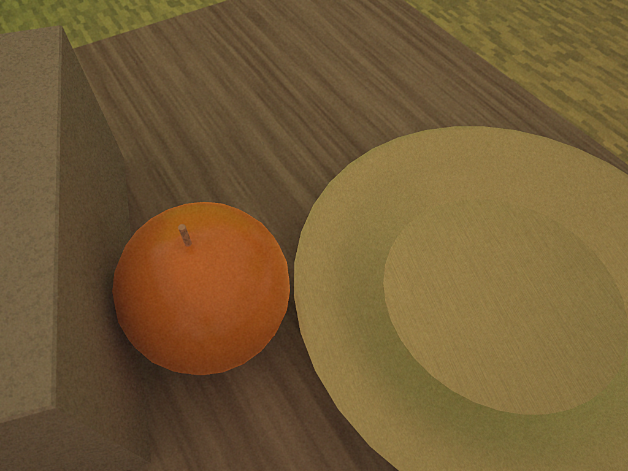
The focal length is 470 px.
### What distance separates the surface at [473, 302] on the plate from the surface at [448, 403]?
5.2 cm

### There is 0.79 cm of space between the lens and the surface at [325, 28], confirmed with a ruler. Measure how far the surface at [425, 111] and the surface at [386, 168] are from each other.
7.3 cm

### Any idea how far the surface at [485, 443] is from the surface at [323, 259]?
10.1 cm

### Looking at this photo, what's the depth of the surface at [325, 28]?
It looks closer to 35.5 cm, so I'd double-check that 0.79 cm.

